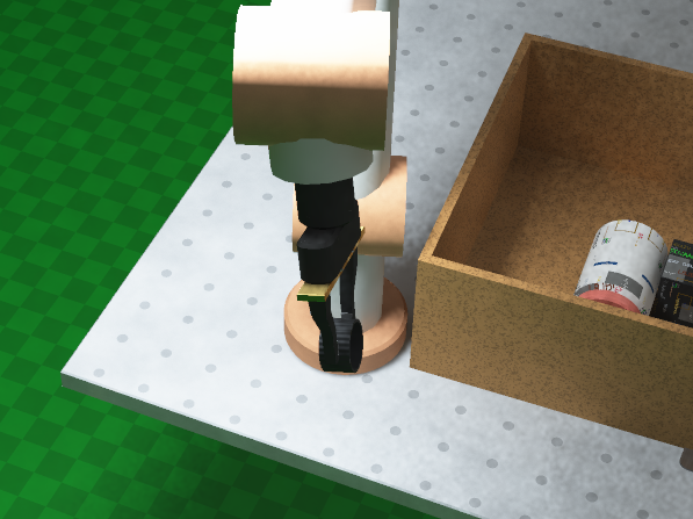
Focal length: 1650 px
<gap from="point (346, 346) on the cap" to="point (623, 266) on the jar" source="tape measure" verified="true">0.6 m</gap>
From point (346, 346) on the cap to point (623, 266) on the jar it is 0.6 m.
